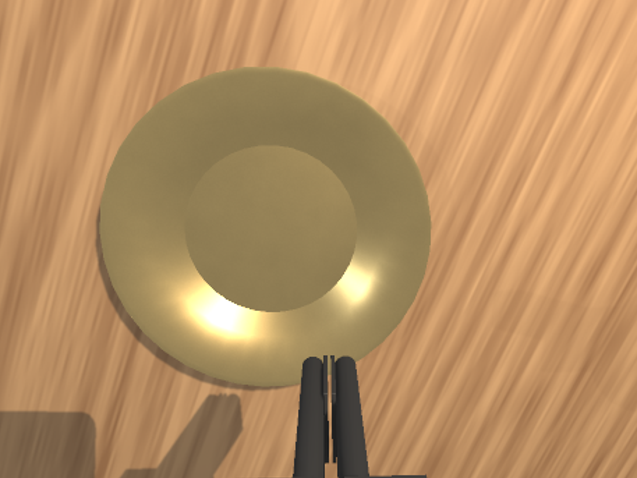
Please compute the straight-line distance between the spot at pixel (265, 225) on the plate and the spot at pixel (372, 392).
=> Around 4.9 inches
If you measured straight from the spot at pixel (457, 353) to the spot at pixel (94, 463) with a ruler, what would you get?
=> Around 9.2 inches
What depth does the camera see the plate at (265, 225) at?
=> Around 9.5 inches
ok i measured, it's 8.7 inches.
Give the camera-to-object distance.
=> 8.7 inches
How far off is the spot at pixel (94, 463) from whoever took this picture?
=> Around 10.1 inches
